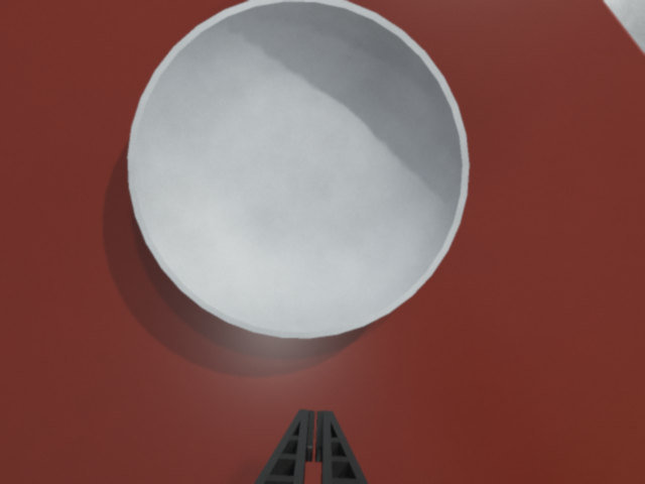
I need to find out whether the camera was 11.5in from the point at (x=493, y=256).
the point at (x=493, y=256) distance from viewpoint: 10.8in
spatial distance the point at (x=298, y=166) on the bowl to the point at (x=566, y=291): 6.2in
